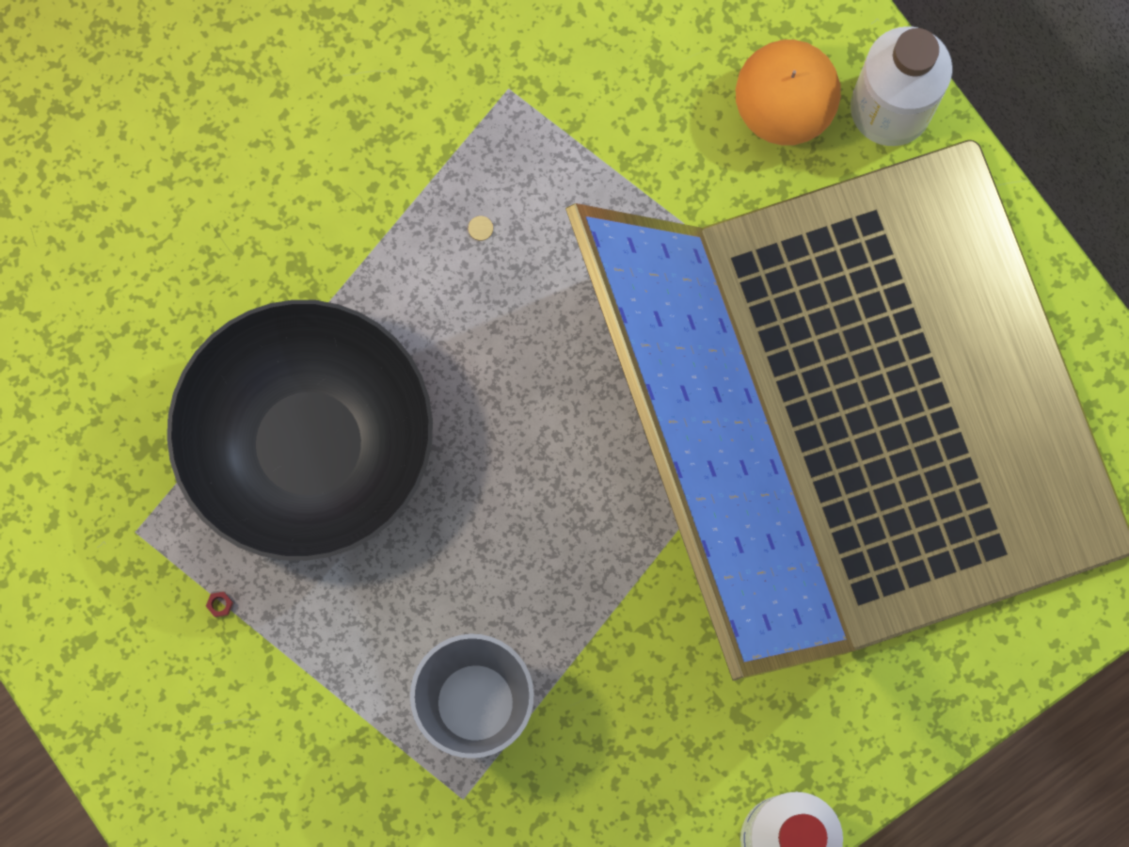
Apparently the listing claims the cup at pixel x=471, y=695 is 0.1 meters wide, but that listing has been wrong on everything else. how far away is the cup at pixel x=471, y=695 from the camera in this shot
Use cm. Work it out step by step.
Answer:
Physical span ≈ 8.1 cm
Opposite edges: (410, 696), (532, 696)
Span in pixels = 532 - 410 = 122 px
Focal length ≈ 2300 px
Distance = focal length * physical span / span in pixels = 2300 * 8.1 / 122 = 152.7 cm
